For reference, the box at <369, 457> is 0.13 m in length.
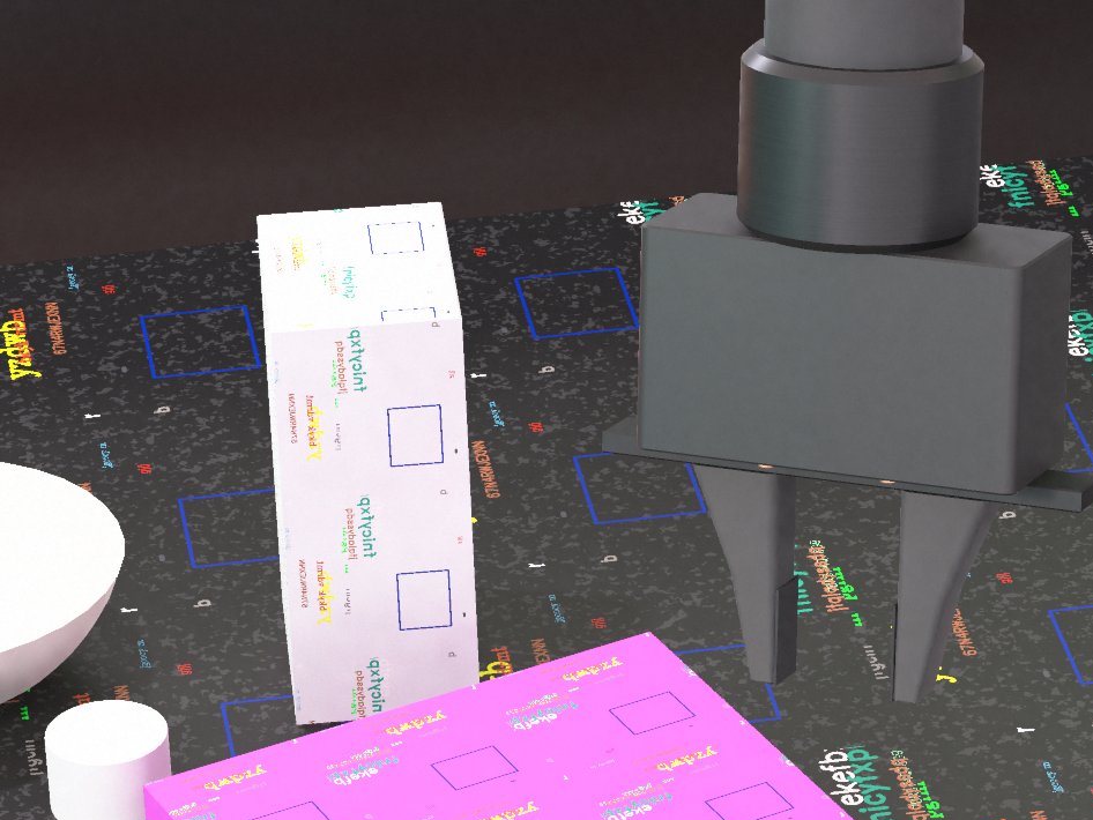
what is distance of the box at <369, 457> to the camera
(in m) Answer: 1.54 m
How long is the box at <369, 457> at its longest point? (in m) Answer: 0.13 m
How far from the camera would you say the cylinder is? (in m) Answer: 1.52 m
